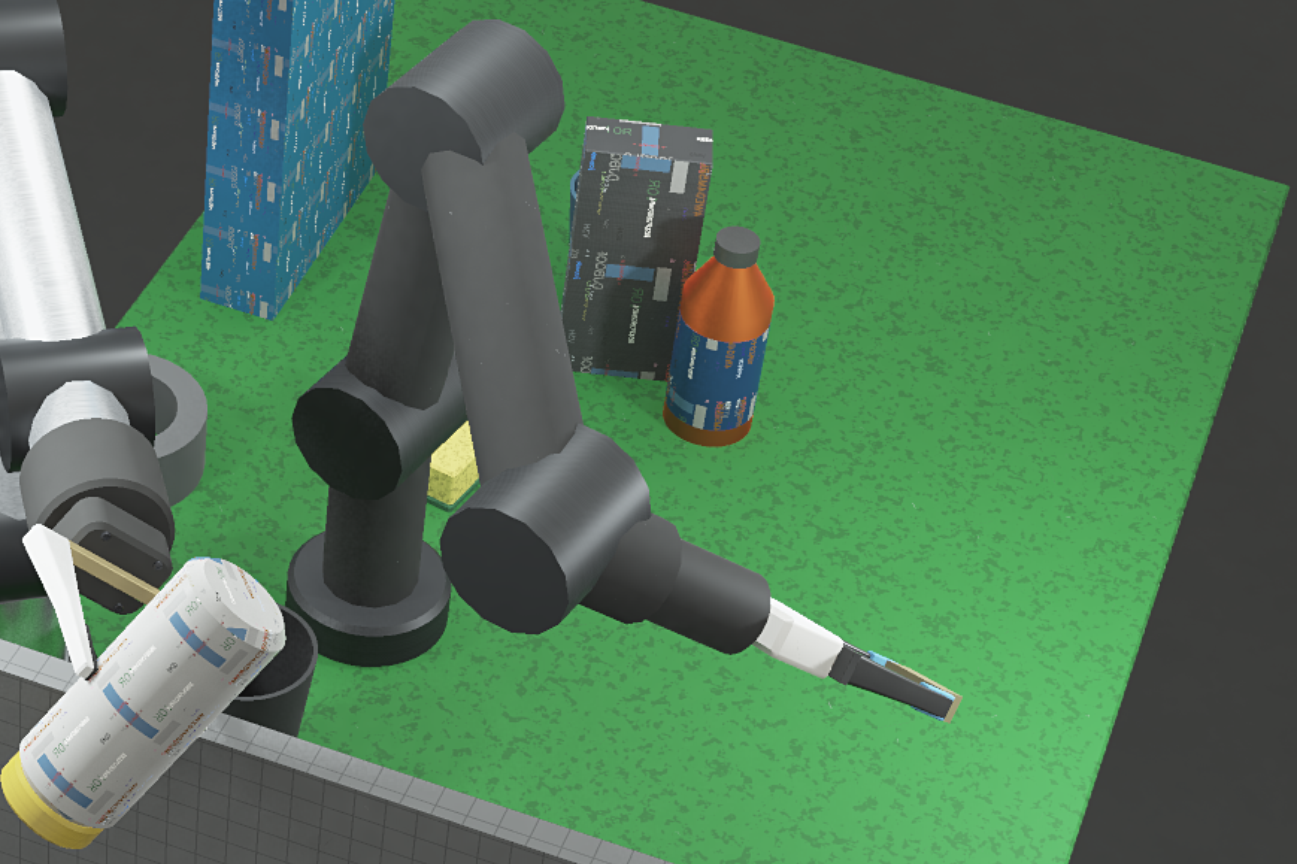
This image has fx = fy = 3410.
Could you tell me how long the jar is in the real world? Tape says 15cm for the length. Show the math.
Physical span: about 15.0 cm (your figure)
No estimate is needed, so the answer is 15.0 cm.
